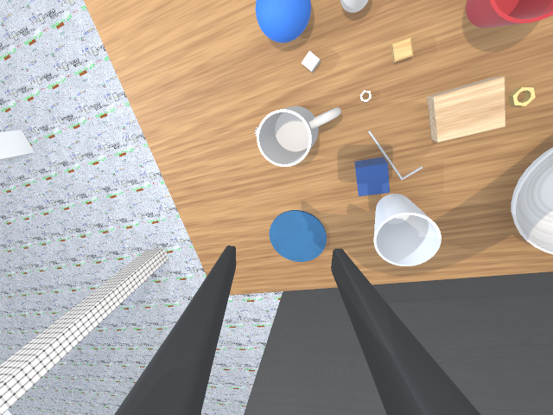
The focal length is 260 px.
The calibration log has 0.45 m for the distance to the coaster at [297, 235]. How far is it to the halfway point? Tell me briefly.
Going by the figure you gave, it's 0.225 m.
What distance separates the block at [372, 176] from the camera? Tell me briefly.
Measured from the camera, the block at [372, 176] is 0.346 m away.
